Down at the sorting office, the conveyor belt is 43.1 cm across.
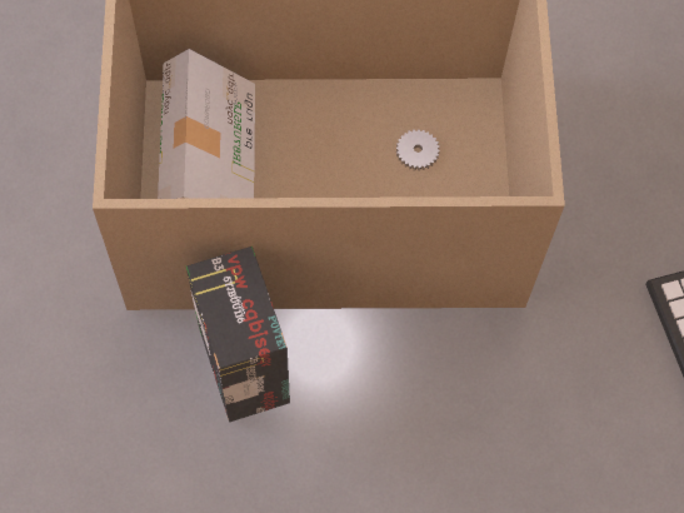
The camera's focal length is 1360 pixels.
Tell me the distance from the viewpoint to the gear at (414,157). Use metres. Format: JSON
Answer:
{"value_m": 1.356}
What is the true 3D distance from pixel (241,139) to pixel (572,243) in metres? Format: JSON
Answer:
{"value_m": 0.336}
